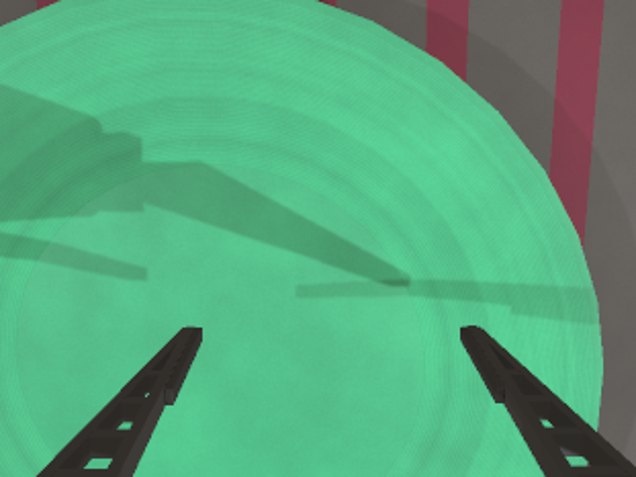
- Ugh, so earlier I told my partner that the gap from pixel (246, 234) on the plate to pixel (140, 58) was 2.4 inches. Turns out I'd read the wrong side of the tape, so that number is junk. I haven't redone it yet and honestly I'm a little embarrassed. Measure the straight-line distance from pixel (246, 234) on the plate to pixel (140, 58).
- Approximately 2.7 inches
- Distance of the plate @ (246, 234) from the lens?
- Approximately 8.2 inches
